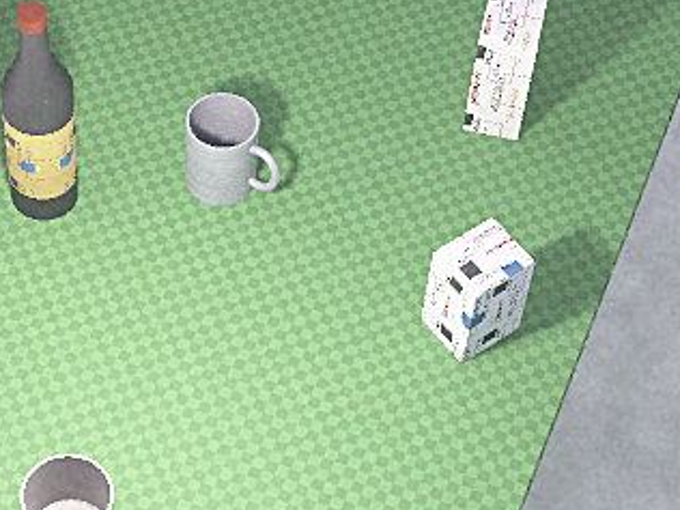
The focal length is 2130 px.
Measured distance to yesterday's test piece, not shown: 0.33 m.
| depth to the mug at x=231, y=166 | 2.33 m |
